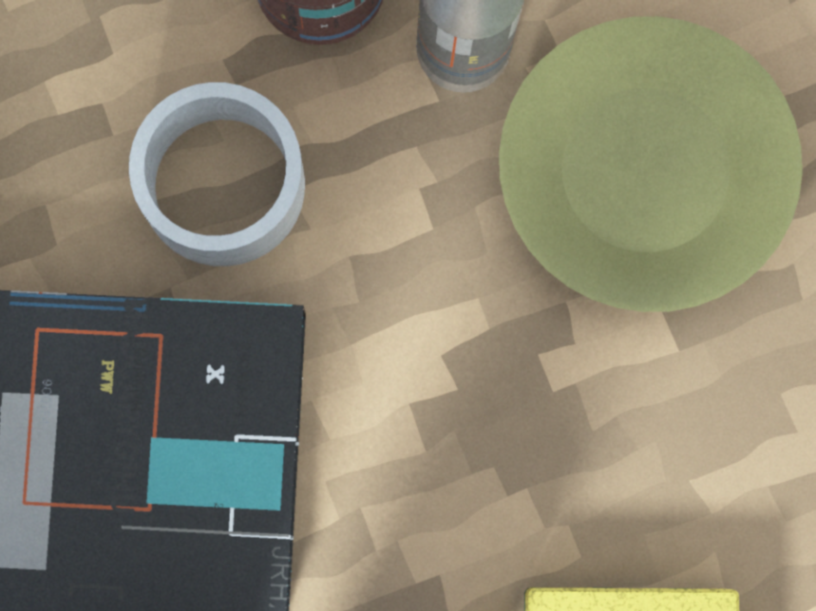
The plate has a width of 0.165 meters.
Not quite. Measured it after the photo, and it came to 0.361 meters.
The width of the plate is 0.361 meters.
